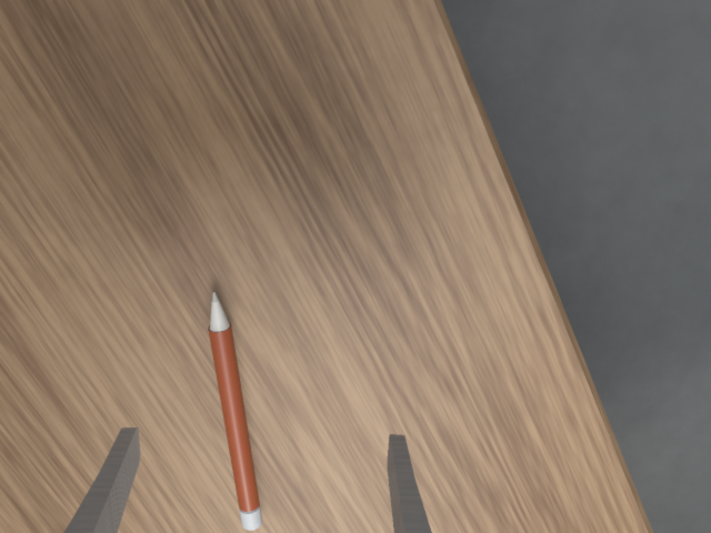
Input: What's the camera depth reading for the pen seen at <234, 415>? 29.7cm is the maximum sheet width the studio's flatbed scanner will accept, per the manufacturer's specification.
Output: Depth: 24cm.
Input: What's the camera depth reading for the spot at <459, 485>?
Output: Looks like 26.3cm.
